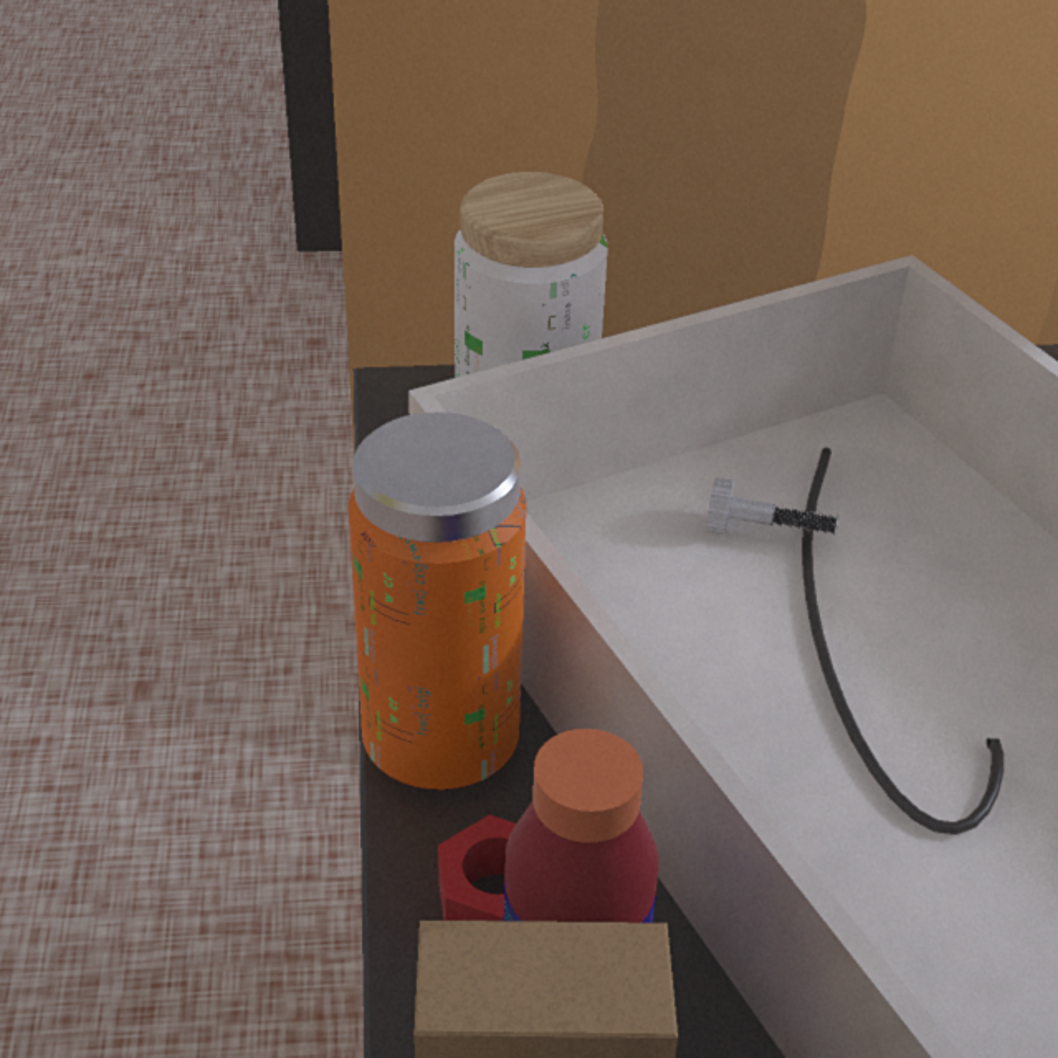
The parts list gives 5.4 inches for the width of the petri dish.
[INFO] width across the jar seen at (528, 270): 2.6 inches
